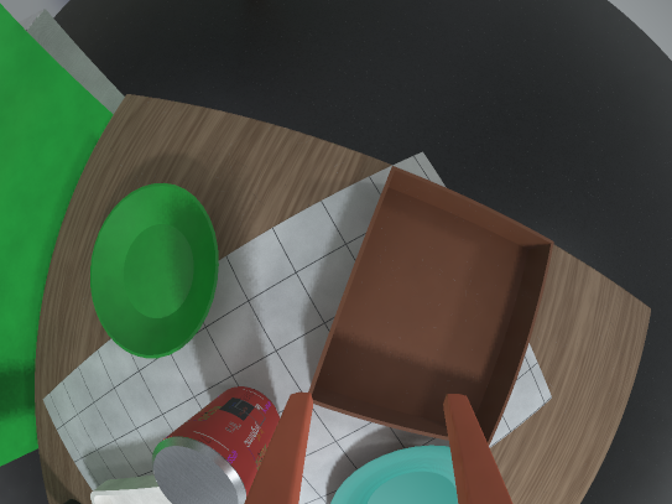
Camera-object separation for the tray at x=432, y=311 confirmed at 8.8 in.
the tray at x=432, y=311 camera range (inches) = 8.8
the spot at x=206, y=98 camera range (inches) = 41.7
